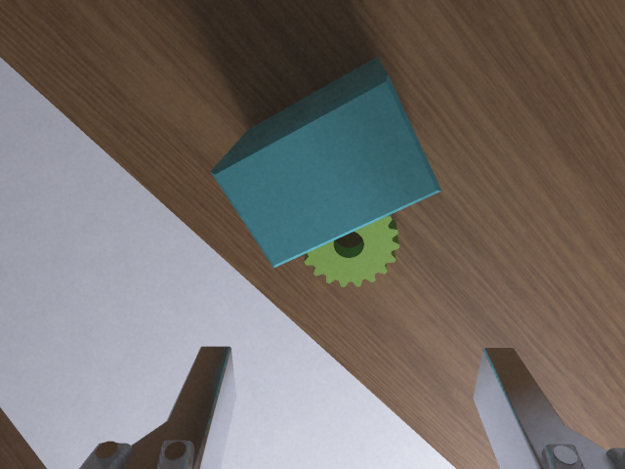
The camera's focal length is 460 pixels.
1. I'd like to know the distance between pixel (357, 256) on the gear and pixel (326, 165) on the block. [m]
0.077
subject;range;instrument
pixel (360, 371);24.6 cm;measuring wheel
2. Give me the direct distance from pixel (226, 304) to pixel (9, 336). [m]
0.127
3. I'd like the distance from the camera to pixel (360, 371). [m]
0.246
